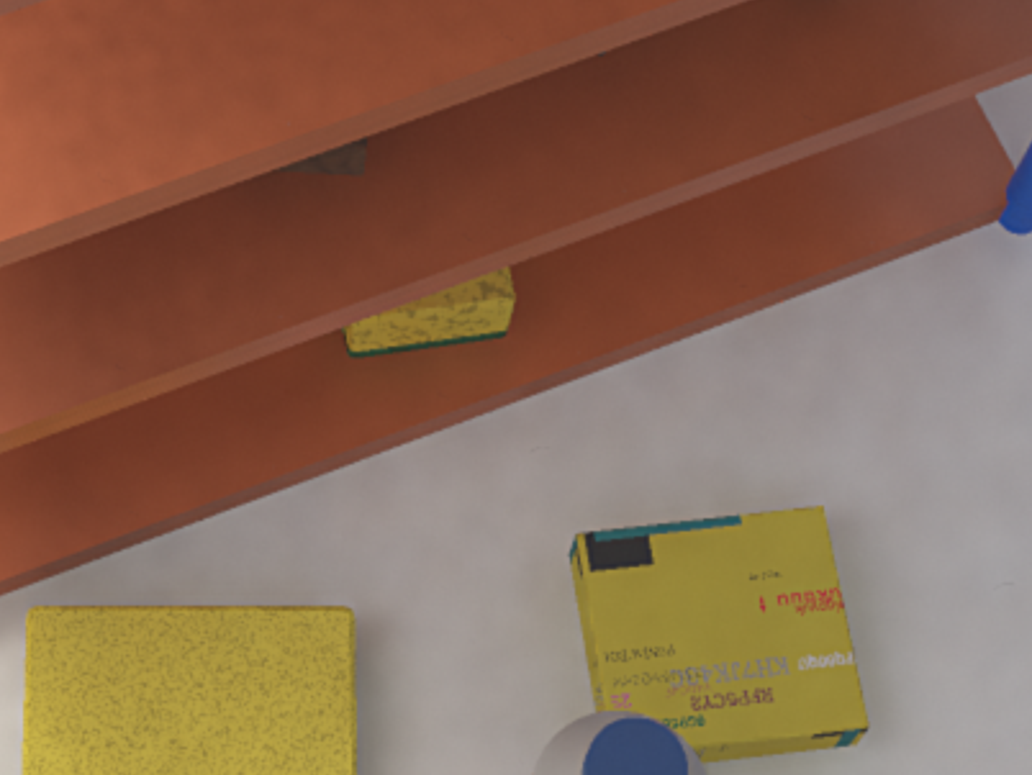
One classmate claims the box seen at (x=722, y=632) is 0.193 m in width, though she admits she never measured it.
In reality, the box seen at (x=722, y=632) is 0.088 m wide.
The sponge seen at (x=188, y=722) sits 1.027 m from the camera.
